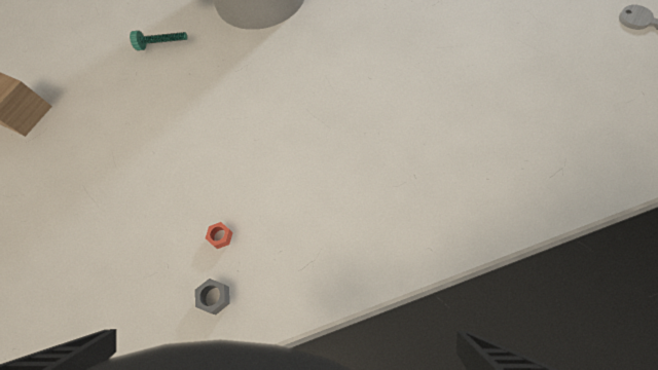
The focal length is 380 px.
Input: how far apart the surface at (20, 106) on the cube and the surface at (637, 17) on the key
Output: 42.6 cm
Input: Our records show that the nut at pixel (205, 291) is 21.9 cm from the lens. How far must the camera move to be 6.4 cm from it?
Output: 15.5 cm
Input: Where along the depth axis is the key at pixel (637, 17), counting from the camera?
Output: 27.3 cm
